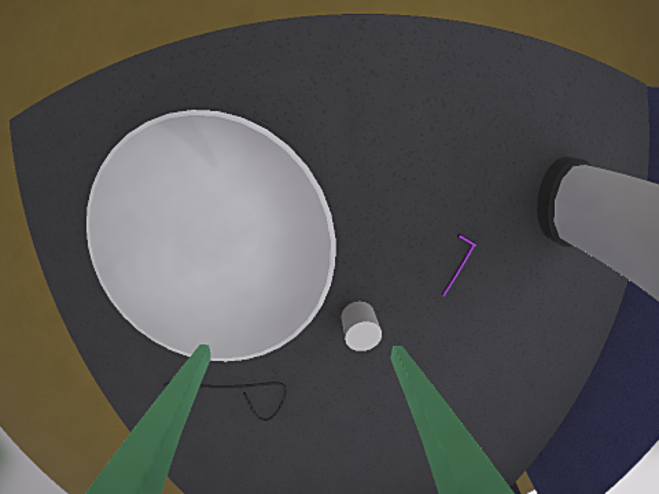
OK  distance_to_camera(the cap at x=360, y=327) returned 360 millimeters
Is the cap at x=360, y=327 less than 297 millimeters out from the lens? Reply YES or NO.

NO

